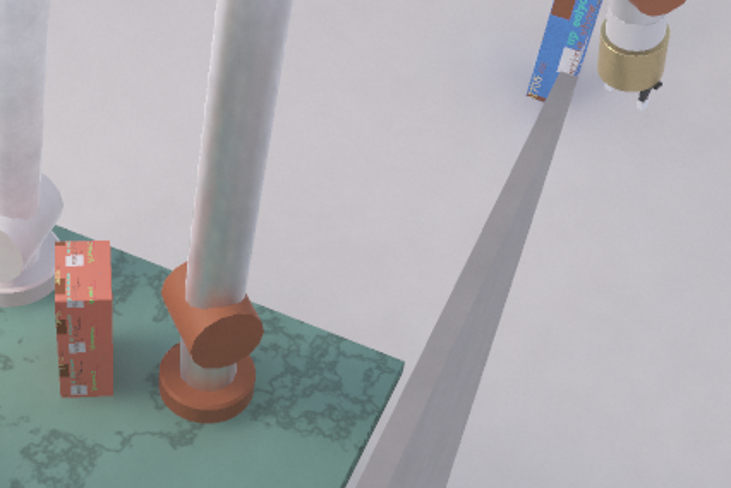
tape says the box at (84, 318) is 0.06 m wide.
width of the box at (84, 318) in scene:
0.06 m
